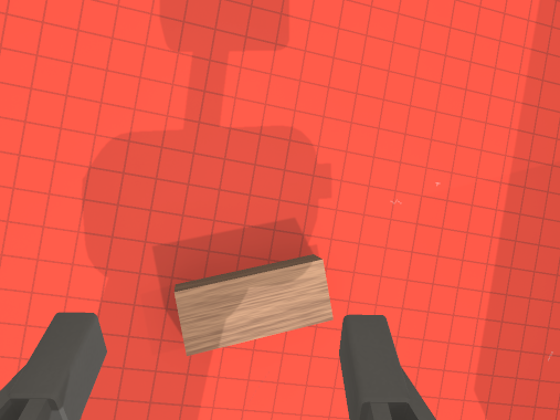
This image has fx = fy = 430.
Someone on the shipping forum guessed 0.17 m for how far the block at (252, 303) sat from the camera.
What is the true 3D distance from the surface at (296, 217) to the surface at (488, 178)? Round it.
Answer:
about 0.1 m
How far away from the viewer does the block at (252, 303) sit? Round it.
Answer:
about 0.19 m
